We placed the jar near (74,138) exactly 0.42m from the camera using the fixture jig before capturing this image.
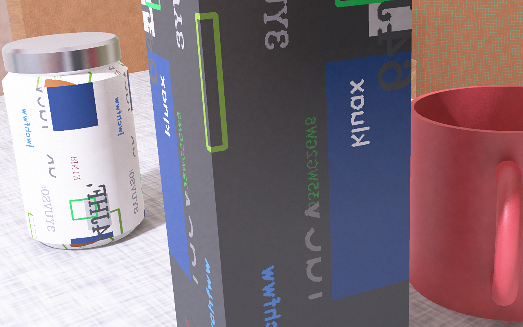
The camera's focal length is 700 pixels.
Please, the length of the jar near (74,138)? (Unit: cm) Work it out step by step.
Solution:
Distance ≈ 42.0 cm (as stated)
Edges: (59, 34), (86, 247)
Apparent size = sqrt((86 - 59)^2 + (247 - 34)^2) = 215 px
Real size = distance * apparent size / focal length = 42.0 * 215 / 700 = 12.9 cm
